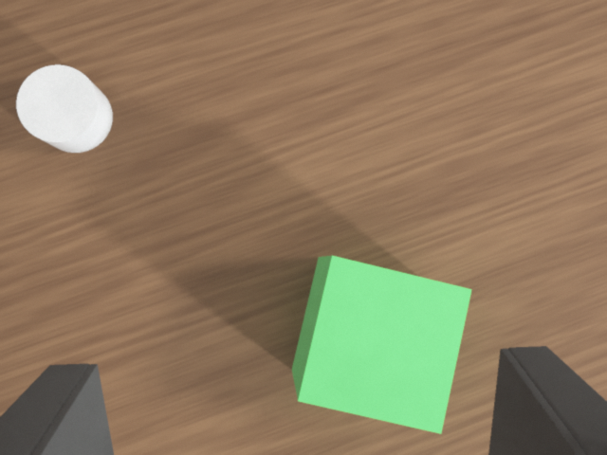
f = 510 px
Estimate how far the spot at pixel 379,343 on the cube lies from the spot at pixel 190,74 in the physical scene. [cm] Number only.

15

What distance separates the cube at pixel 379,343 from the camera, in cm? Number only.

18

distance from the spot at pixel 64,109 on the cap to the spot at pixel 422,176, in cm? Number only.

16

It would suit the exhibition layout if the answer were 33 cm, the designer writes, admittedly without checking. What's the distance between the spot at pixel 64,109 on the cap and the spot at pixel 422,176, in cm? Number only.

16

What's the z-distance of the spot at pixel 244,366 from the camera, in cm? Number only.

23

